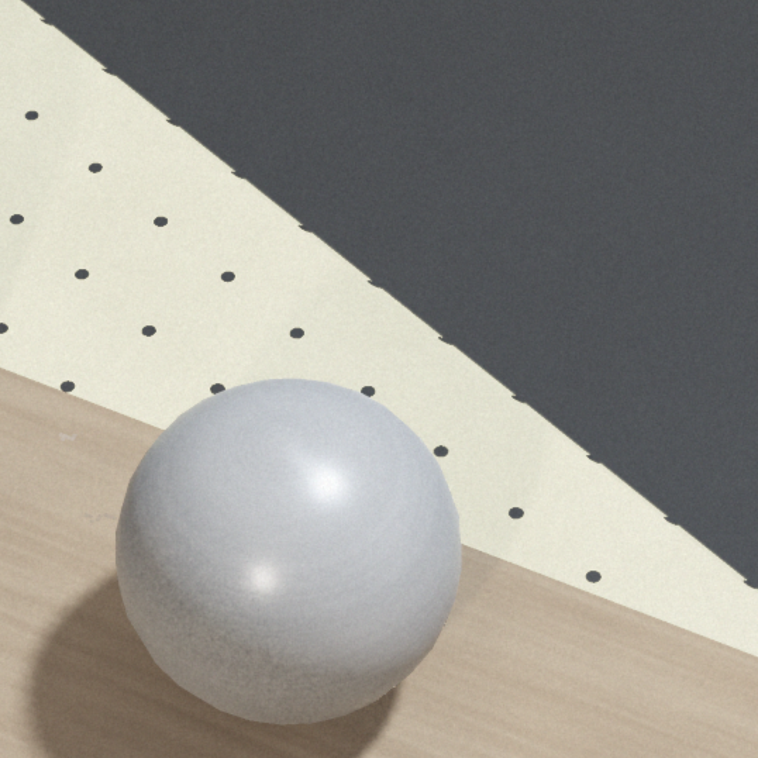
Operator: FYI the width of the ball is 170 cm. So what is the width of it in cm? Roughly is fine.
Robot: It looks closer to 6 cm, so I'd double-check that 170 cm.
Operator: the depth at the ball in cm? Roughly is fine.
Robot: 53 cm
